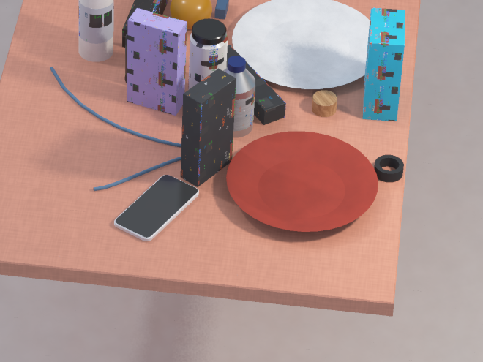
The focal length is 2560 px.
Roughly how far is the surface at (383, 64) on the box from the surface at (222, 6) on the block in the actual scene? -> 0.39 metres.
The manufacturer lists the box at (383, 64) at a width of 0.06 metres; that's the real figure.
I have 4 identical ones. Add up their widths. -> 0.24 metres.
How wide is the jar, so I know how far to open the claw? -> 0.06 metres.
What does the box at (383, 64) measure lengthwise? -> 0.19 metres.
